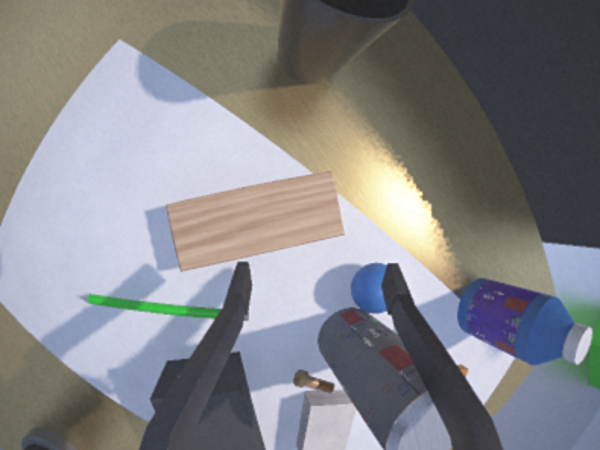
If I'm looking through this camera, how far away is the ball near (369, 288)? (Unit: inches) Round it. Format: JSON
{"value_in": 8}
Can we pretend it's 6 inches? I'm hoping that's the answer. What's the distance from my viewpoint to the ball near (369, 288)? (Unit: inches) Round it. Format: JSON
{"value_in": 8}
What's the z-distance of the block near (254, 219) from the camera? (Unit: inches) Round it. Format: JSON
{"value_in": 8}
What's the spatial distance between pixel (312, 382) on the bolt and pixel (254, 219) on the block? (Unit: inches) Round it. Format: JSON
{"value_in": 6}
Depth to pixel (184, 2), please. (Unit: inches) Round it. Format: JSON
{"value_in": 8}
